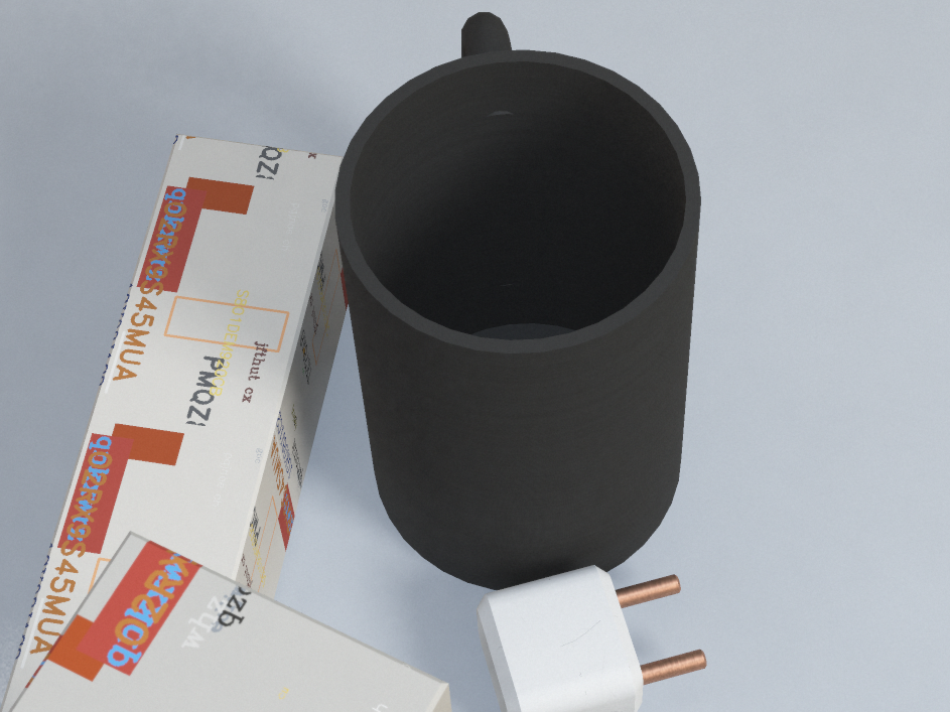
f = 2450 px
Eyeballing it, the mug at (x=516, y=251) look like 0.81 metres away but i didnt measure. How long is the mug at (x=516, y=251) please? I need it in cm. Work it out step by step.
Distance from the camera ~ 53.9 cm
Edge pixels: (488, 12), (574, 569)
Size in pixels = sqrt((574 - 488)**2 + (569 - 12)**2) = 564 px
Real size = distance from the camera * size in pixels / focal length = 53.9 * 564 / 2450 = 12.4 cm
